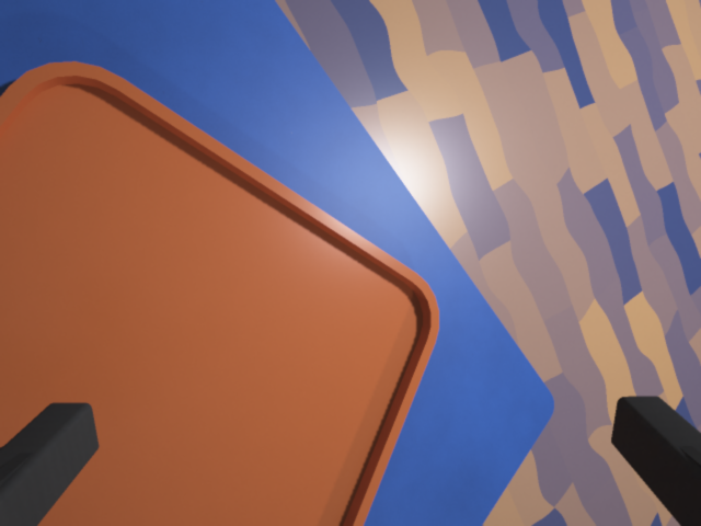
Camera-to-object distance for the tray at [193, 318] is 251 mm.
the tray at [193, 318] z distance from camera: 251 mm.
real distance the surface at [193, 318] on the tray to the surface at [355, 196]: 126 mm.
